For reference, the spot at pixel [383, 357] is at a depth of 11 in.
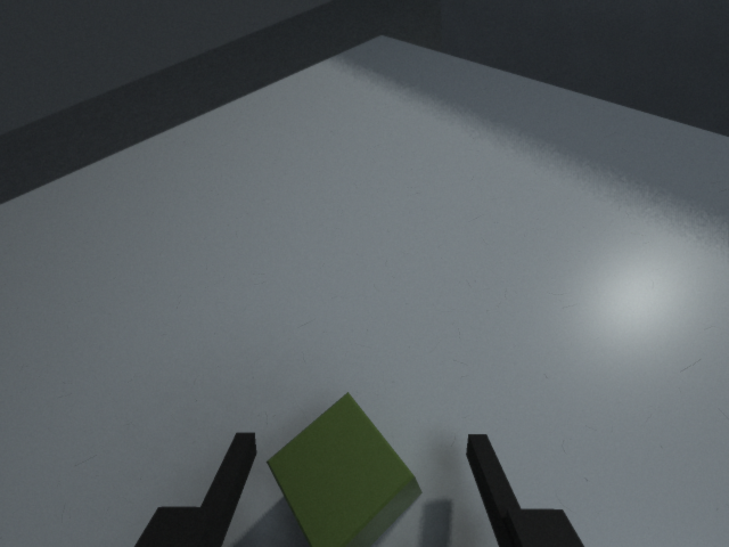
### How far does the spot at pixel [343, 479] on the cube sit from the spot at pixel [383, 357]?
4 in.

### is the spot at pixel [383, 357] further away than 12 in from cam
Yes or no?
No.

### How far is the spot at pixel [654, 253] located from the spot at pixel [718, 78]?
16 in.

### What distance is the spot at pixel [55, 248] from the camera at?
19 in.

